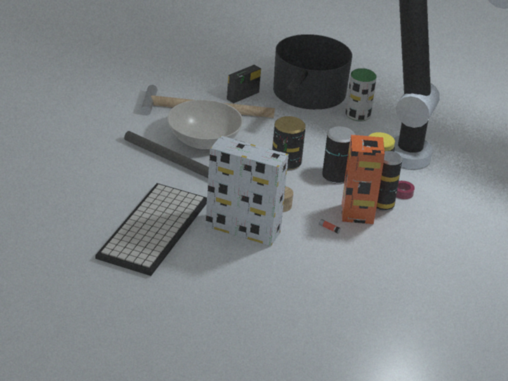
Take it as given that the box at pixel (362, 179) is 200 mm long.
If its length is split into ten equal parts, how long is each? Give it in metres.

0.02 m

